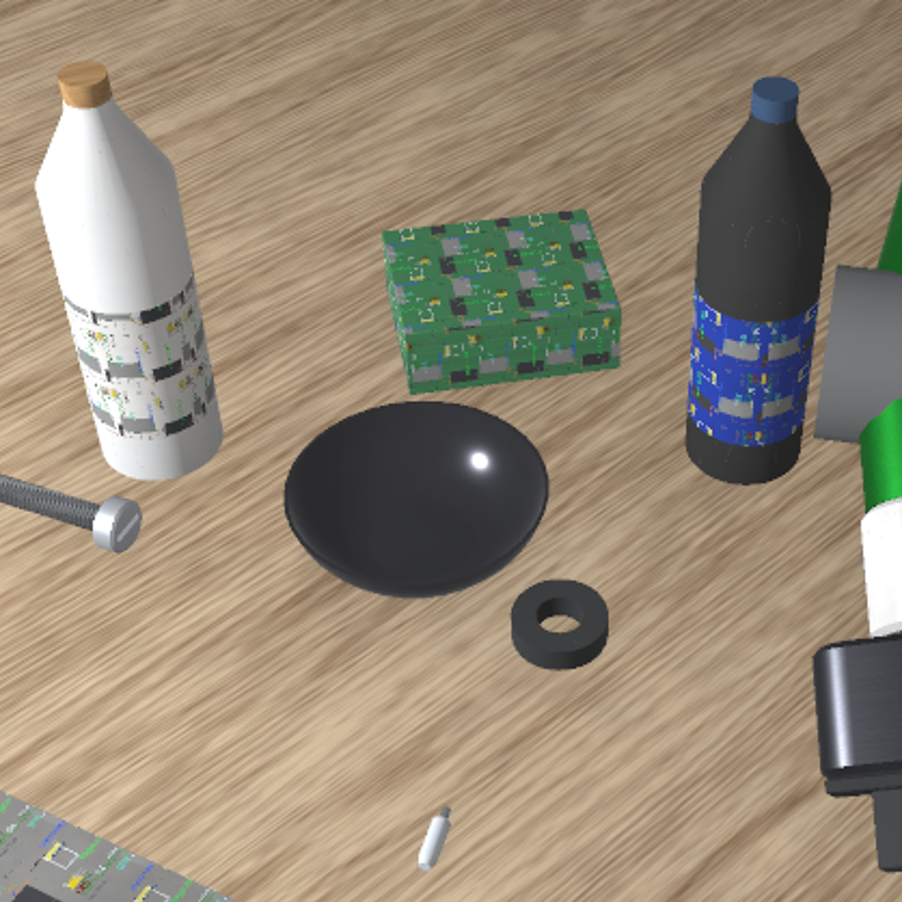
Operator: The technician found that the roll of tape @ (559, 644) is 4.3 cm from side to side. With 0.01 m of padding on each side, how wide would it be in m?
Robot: It works out to 0.063 m.
